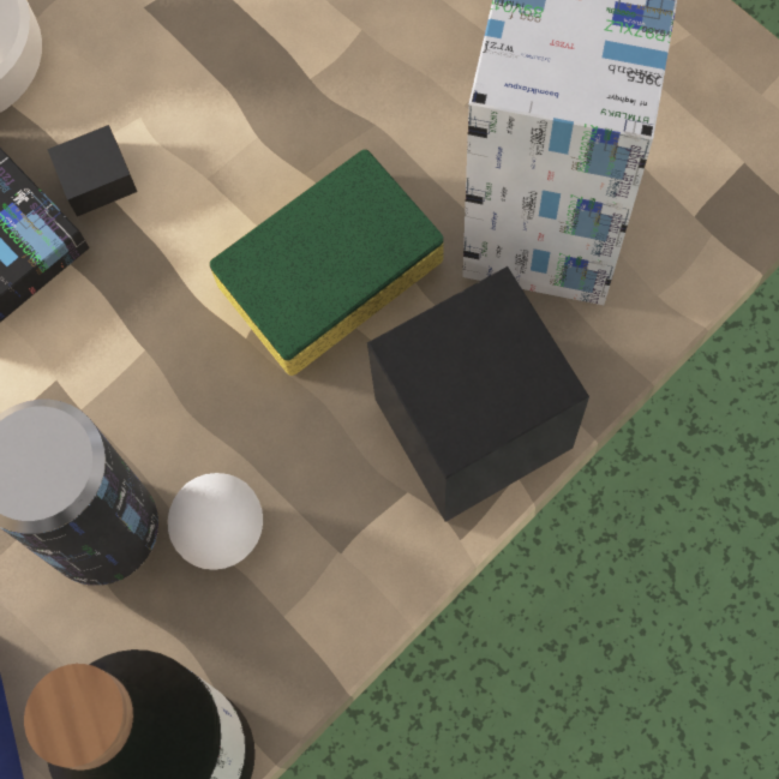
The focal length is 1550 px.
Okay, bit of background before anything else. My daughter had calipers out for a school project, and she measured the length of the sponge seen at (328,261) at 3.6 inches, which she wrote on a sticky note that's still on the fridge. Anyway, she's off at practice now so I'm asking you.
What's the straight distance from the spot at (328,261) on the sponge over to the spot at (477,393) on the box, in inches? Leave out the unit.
4.5

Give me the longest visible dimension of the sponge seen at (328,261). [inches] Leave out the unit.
3.6

